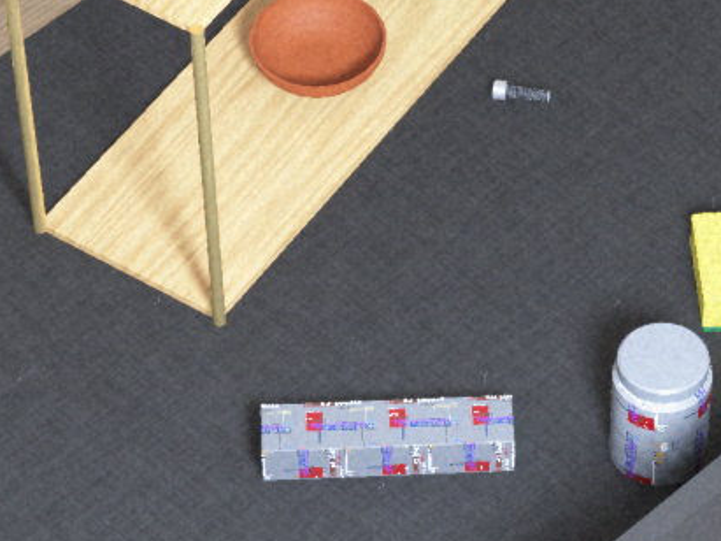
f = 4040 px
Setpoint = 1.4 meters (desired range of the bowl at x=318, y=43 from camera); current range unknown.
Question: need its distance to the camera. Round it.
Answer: 3.3 meters

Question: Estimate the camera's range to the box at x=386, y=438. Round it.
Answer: 3 meters

